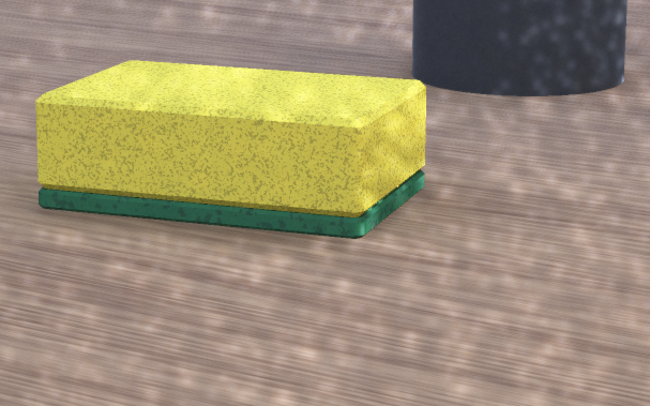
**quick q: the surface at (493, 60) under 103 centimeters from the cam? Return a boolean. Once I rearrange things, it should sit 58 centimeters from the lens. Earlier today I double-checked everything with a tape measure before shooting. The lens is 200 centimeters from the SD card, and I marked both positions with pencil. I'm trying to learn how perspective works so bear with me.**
true

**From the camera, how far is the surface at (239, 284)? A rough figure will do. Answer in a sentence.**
The surface at (239, 284) is at a depth of 50 centimeters.

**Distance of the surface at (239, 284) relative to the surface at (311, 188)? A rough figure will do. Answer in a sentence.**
In the real scene, the surface at (311, 188) and the surface at (239, 284) are separated by 5 centimeters, point to point.

